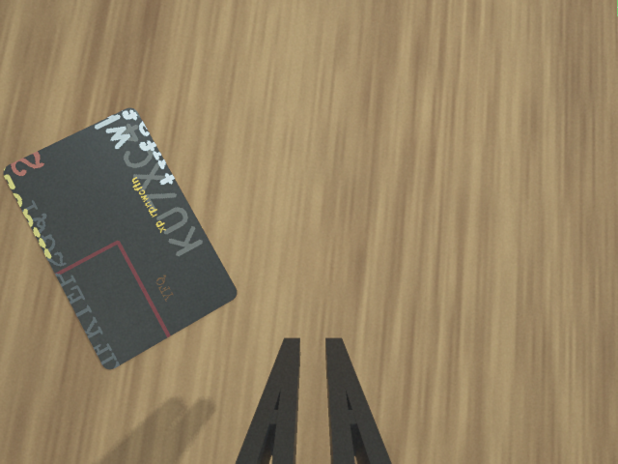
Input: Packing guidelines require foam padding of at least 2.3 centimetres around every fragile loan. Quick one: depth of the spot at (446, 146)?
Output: approximately 16.3 centimetres
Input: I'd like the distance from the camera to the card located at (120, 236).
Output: approximately 14.6 centimetres
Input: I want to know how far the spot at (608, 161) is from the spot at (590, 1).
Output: approximately 7.6 centimetres
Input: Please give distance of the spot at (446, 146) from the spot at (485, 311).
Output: approximately 6.9 centimetres
